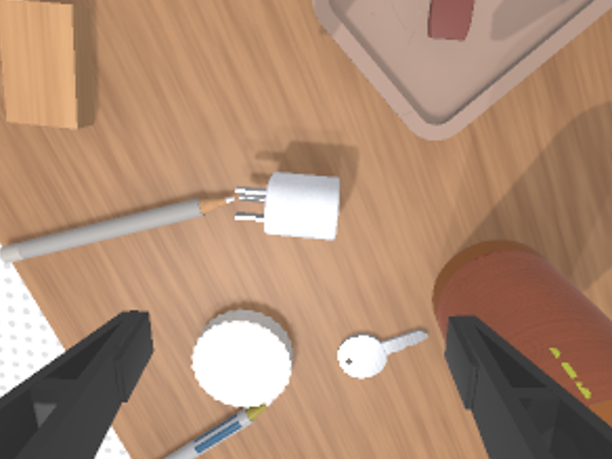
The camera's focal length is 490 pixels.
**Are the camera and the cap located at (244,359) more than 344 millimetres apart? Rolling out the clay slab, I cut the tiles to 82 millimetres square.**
no

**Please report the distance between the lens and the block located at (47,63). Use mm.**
220

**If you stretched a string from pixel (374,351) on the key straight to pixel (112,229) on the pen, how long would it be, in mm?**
156

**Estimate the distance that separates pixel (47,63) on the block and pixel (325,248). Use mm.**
160

